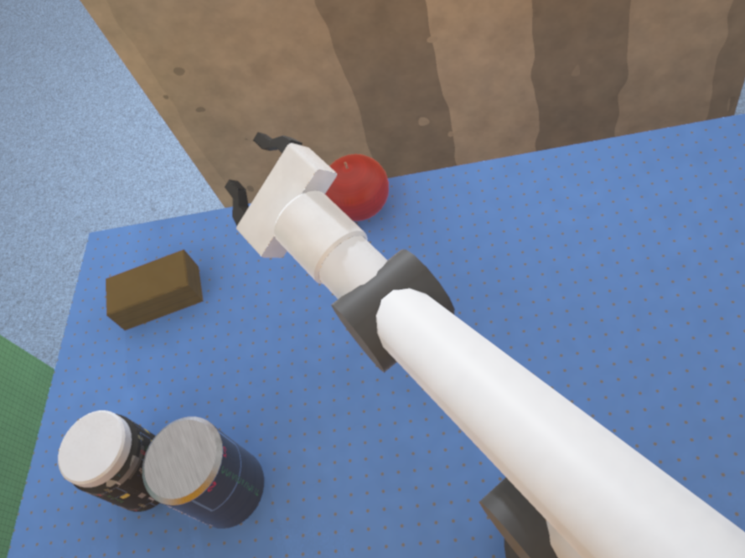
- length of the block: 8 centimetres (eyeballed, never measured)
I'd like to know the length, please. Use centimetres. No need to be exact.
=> 11
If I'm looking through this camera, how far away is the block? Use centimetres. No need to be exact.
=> 77
